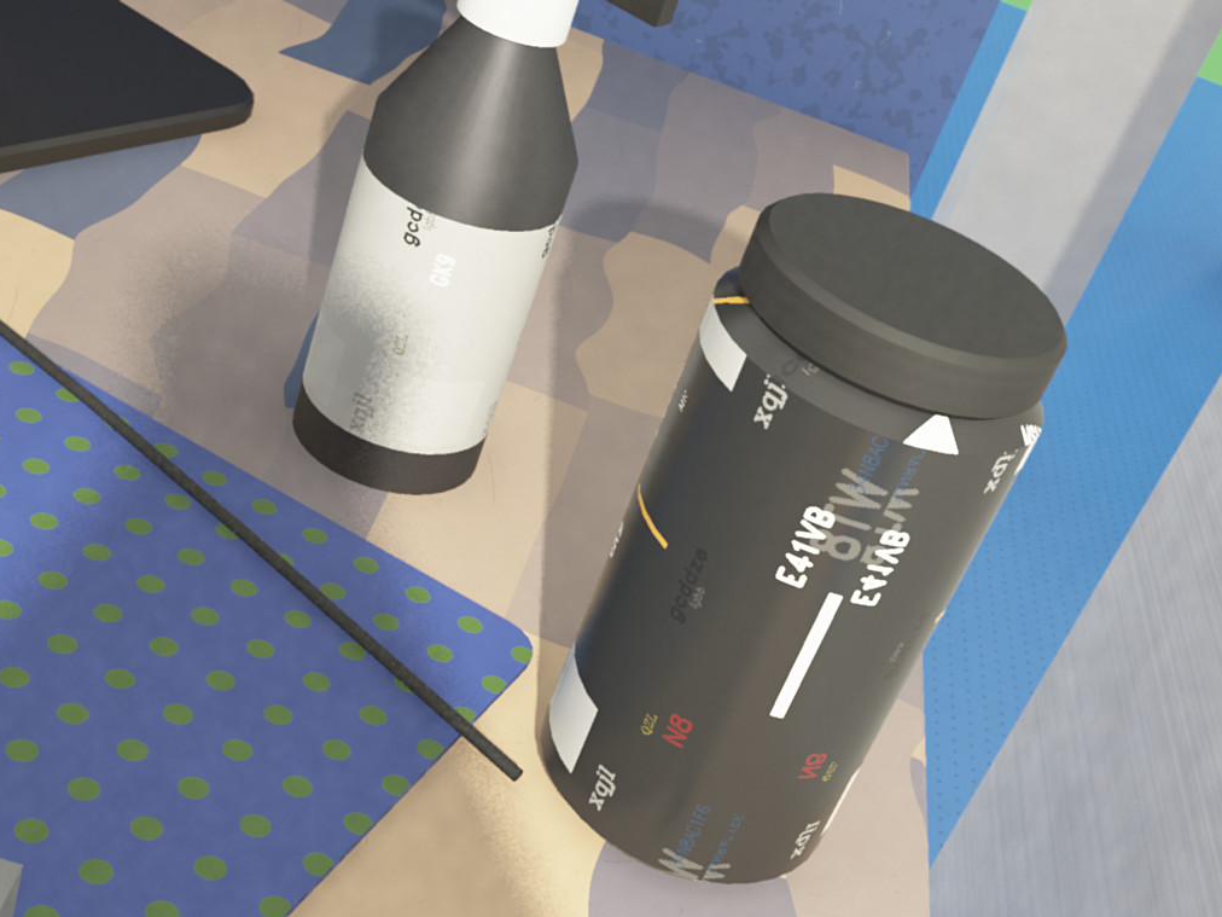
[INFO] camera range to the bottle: 47.5 centimeters.
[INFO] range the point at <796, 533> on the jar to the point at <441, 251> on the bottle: 15.7 centimeters.
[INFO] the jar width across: 7.3 centimeters.
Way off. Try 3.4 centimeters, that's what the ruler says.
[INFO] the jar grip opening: 3.4 centimeters.
